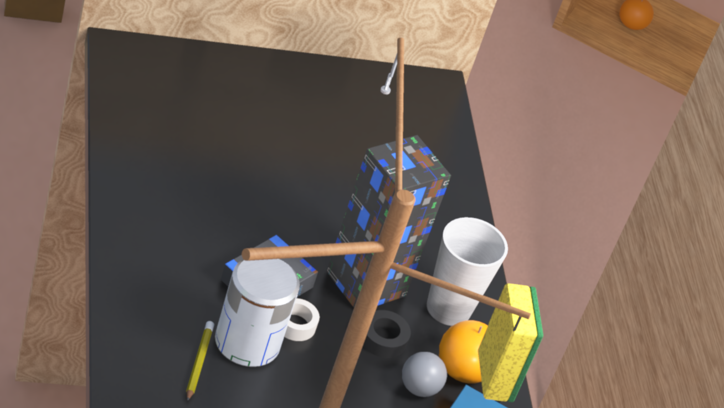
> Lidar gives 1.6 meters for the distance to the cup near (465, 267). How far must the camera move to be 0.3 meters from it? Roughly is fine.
1.3 meters
